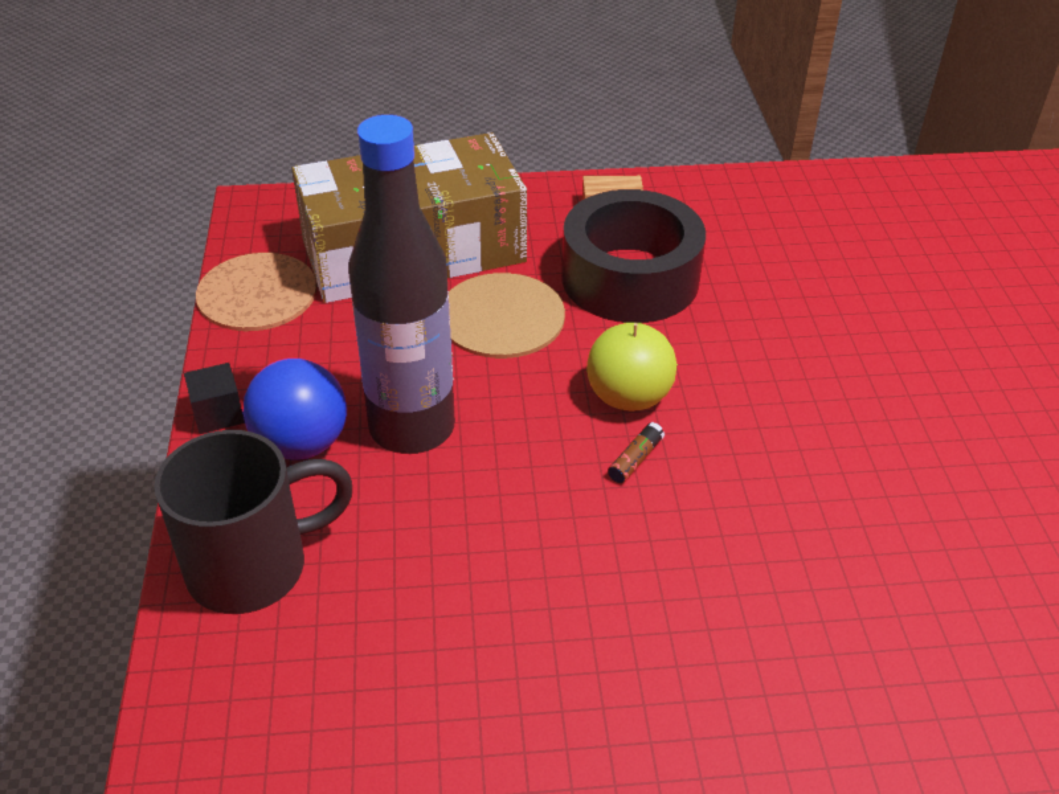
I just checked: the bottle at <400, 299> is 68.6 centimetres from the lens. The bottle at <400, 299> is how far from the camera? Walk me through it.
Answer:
Distance ≈ 68.6 cm (your figure)
There's nothing to calculate: the depth is 68.6 cm.
